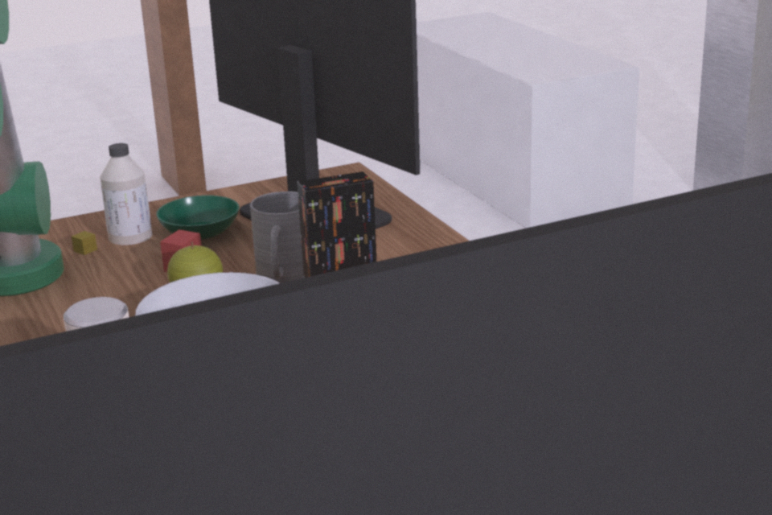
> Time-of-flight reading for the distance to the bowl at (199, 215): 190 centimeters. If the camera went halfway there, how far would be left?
95 centimeters.
